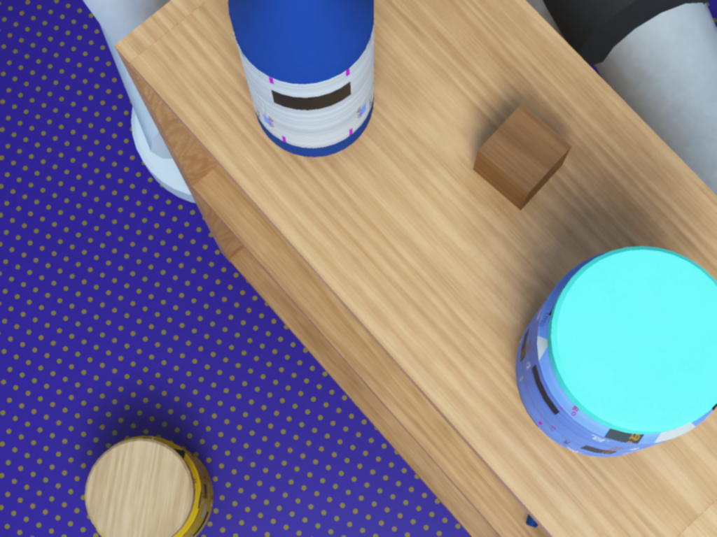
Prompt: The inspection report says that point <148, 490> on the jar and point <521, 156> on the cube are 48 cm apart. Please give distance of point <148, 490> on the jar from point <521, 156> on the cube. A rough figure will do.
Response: 48 cm

